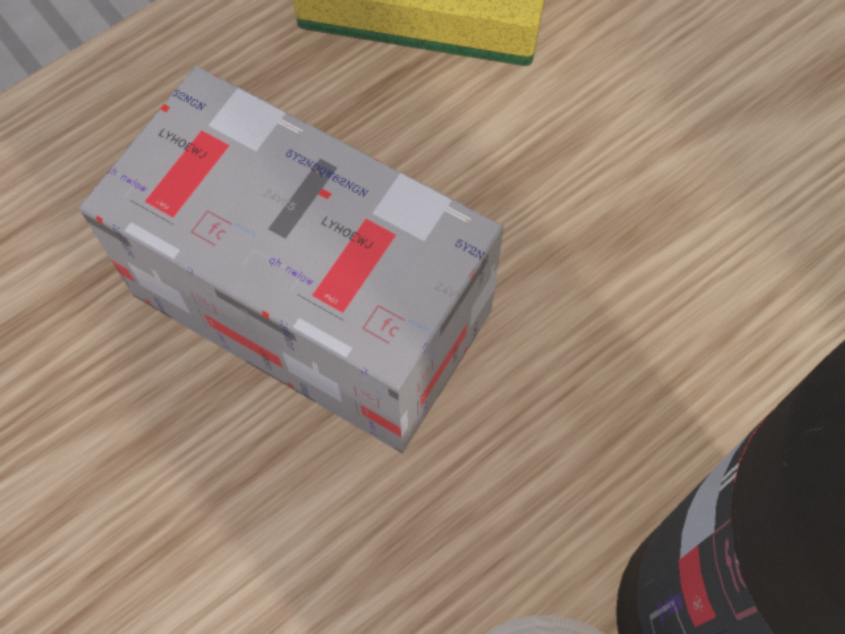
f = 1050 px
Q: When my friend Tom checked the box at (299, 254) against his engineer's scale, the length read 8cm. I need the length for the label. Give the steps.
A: Physical size ≈ 8.0 cm (given)
There's nothing to calculate: the length is 8.0 cm.
